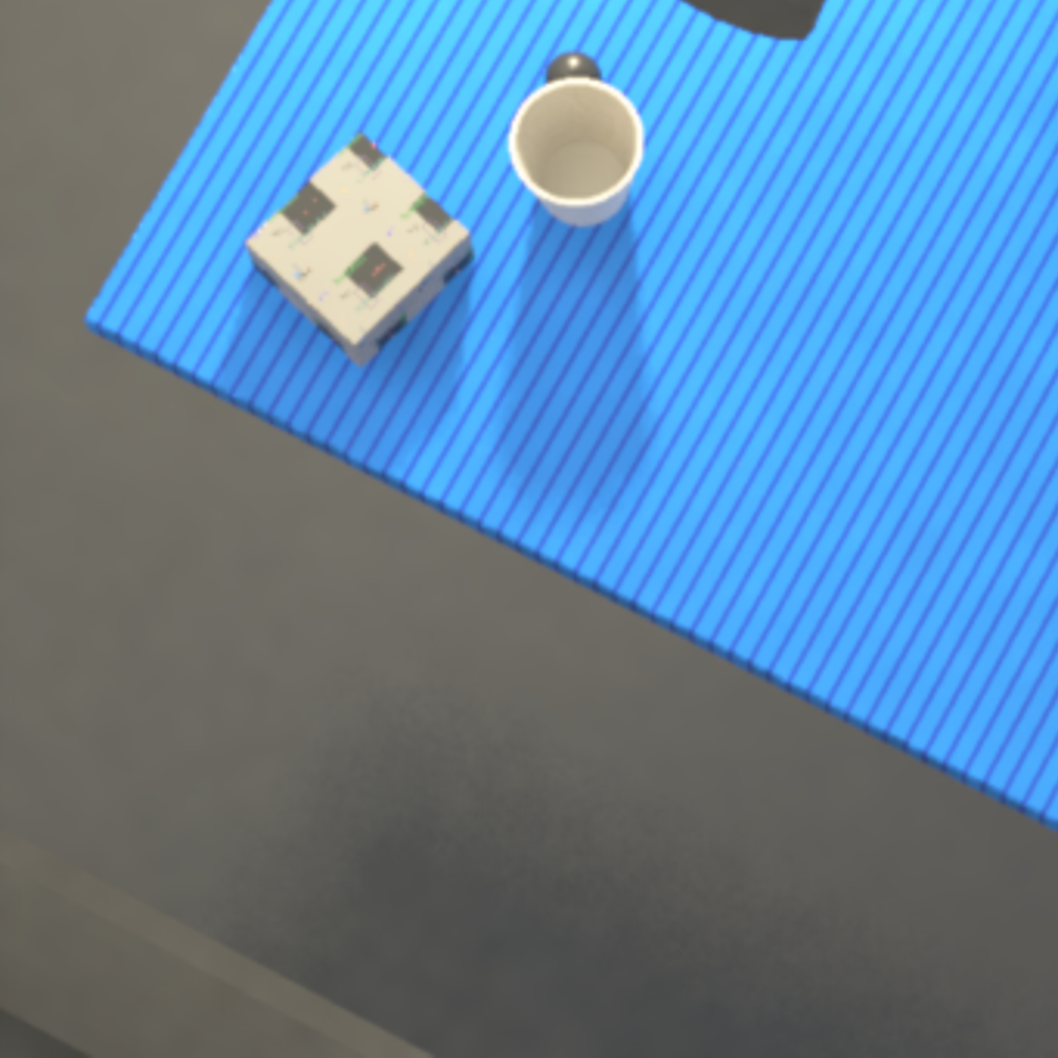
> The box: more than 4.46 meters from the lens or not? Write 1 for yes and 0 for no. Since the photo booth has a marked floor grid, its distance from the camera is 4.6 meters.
1
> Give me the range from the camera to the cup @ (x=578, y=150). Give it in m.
4.68
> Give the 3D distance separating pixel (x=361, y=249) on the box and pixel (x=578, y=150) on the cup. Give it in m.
0.19
